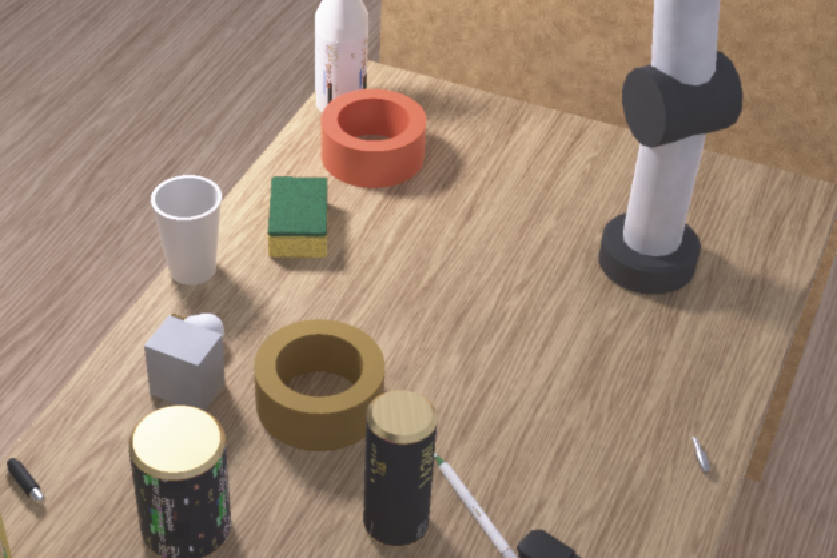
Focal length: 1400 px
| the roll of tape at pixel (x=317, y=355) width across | 10.9 centimeters |
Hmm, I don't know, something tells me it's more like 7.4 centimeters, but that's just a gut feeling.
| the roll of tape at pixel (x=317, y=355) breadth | 10.9 centimeters |
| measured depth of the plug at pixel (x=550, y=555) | 110.2 centimeters |
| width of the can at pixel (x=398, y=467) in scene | 5.1 centimeters |
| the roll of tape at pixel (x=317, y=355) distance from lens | 125.3 centimeters |
